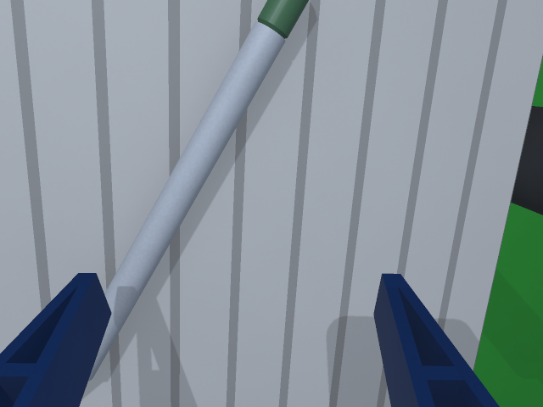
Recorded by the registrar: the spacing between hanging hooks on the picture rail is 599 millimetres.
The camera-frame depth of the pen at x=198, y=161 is 109 millimetres.
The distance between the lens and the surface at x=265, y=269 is 130 millimetres.
